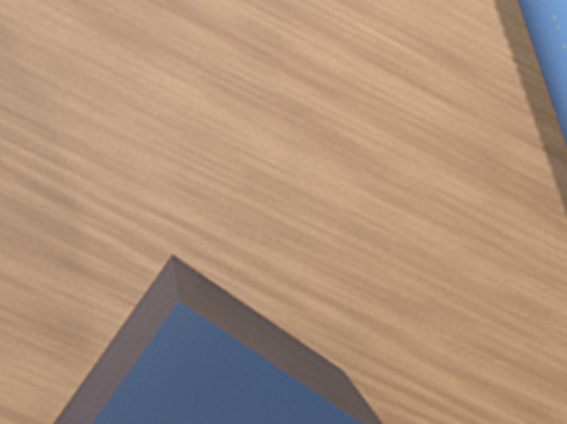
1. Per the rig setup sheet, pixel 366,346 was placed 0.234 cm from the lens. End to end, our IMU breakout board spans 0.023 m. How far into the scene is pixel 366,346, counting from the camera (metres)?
That 0.234 cm doesn't fit this picture. I'd estimate 0.234 m.
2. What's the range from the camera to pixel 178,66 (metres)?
Around 0.224 m
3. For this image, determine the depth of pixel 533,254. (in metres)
Around 0.237 m
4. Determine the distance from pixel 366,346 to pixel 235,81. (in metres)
Around 0.066 m
